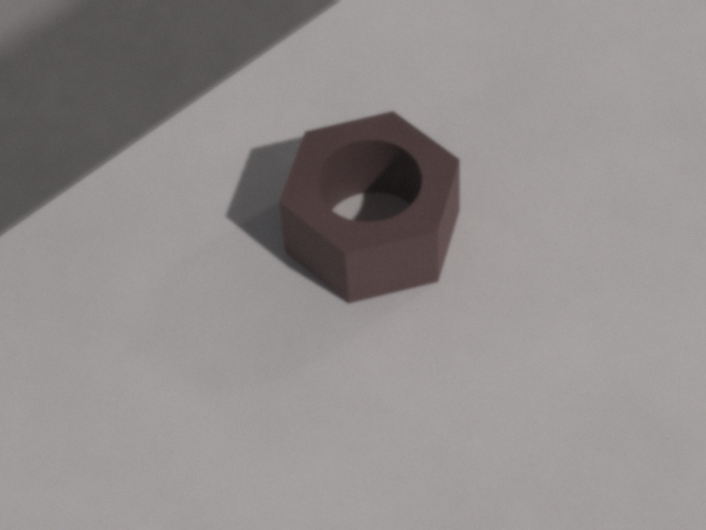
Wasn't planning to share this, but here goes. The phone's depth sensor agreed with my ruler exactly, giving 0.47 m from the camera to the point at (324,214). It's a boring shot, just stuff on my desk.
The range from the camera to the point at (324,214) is 0.47 m.
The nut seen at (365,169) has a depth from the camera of 0.492 m.
